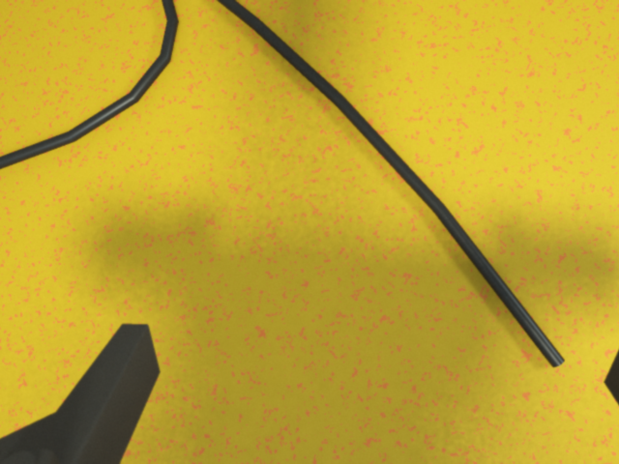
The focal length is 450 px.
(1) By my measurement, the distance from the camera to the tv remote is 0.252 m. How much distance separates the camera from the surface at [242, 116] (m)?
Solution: 0.177 m.
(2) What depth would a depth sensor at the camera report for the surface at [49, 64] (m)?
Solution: 0.192 m.
